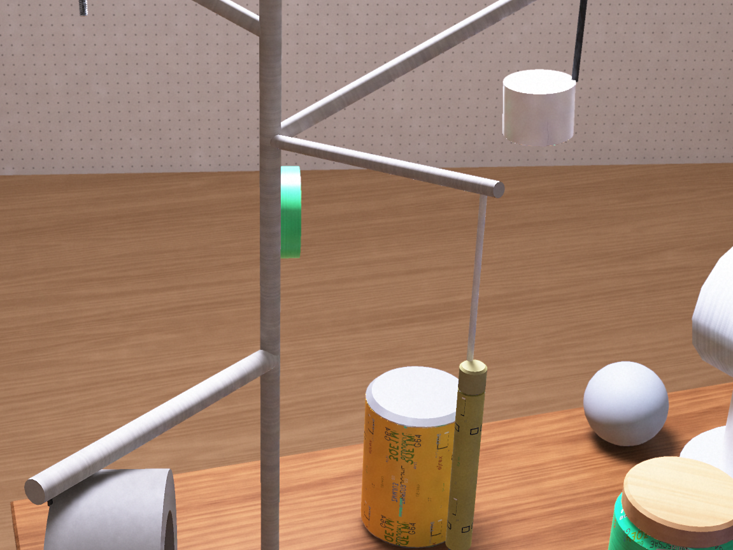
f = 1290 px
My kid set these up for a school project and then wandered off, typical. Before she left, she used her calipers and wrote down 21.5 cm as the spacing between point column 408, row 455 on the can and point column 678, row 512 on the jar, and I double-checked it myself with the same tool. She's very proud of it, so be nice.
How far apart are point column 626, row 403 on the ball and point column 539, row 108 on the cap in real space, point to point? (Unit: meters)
About 0.403 m
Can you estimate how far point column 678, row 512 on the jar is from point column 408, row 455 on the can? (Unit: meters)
0.215 m
